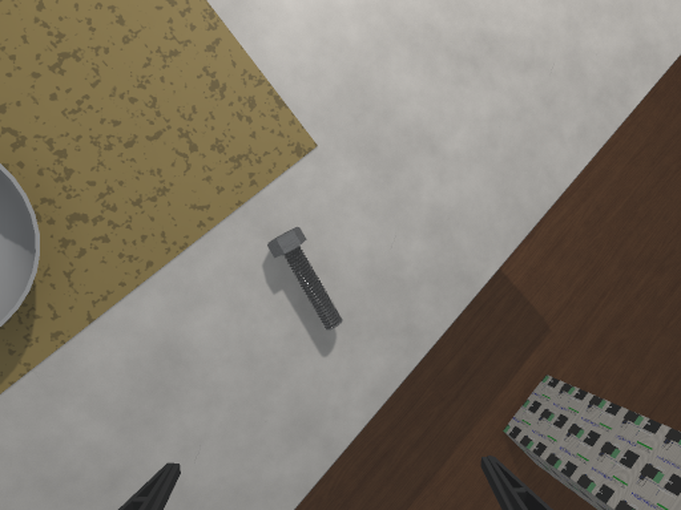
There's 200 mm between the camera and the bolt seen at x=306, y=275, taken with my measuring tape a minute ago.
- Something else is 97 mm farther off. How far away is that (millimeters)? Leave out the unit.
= 297
